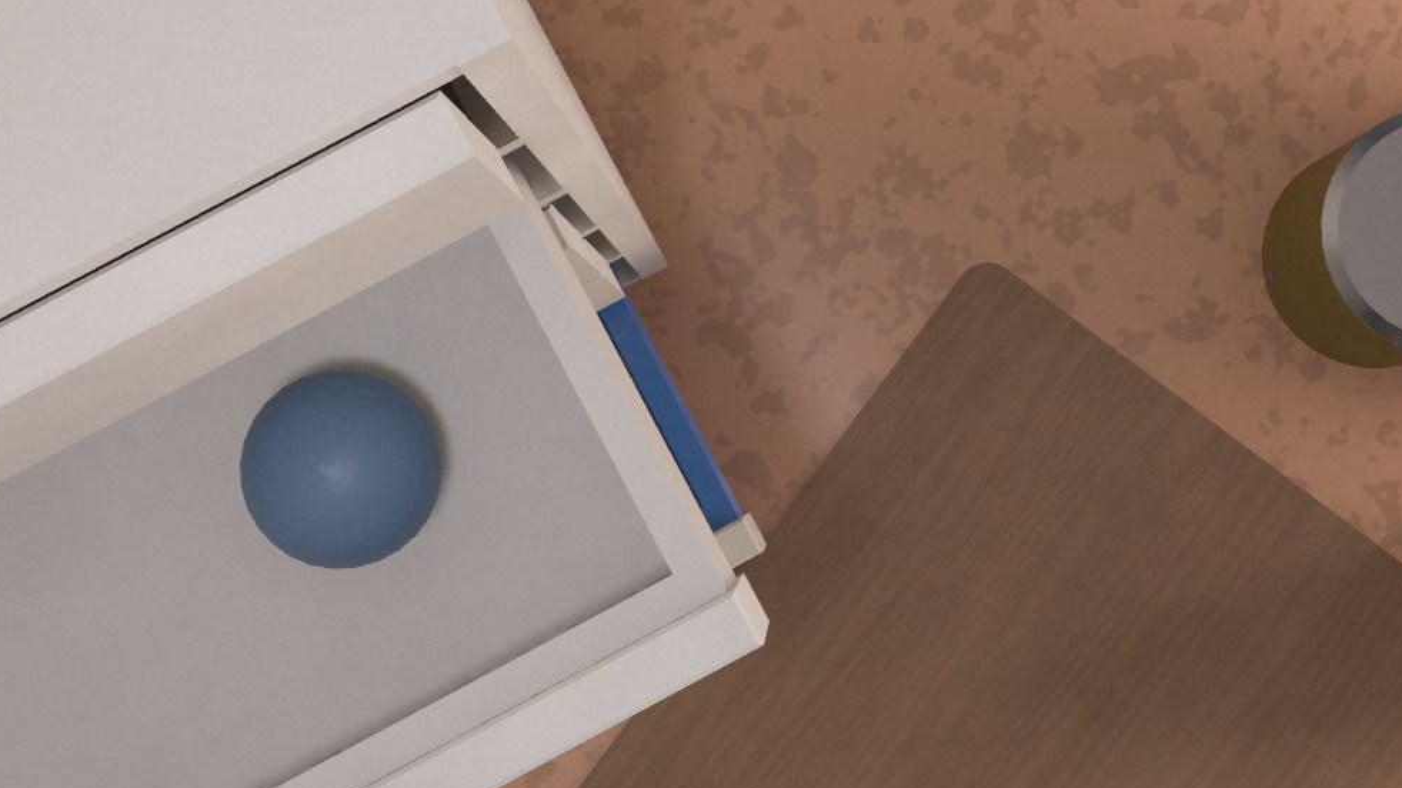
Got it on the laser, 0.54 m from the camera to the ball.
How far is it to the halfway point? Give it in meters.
0.27 m

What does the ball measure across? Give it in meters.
0.04 m

